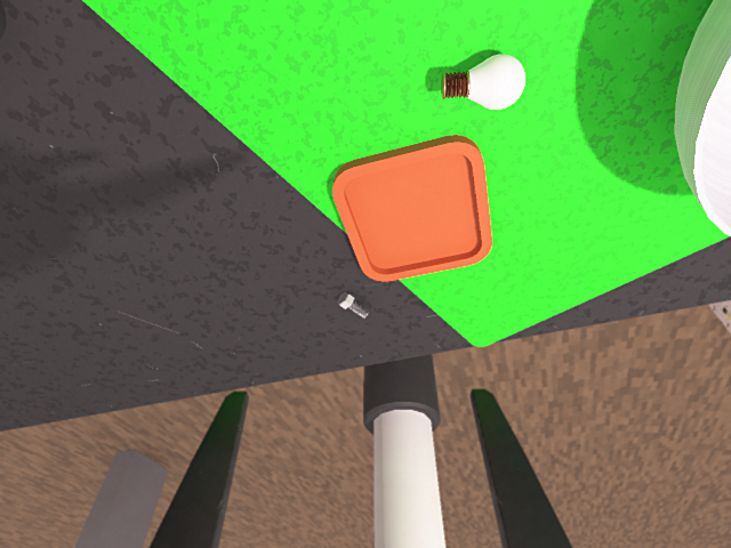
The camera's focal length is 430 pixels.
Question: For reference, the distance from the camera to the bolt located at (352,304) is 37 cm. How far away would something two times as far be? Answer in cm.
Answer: 74 cm.

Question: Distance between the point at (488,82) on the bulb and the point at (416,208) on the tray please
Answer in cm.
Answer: 10.2 cm.

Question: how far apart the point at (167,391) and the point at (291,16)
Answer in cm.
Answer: 41.7 cm.

